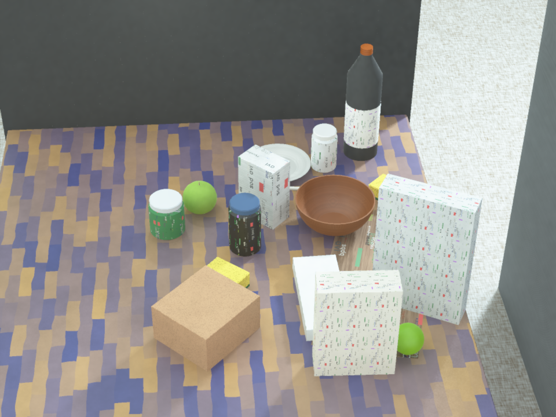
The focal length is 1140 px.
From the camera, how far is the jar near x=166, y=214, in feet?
The camera sees the jar near x=166, y=214 at a depth of 8.6 ft.

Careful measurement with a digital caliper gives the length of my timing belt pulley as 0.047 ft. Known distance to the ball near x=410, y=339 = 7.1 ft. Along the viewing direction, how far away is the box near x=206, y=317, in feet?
The box near x=206, y=317 is at a depth of 7.1 ft.

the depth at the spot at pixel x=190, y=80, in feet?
The range from the camera to the spot at pixel x=190, y=80 is 9 ft.

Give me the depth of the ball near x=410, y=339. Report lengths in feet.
Seen from the camera, the ball near x=410, y=339 lies at a depth of 7.1 ft.

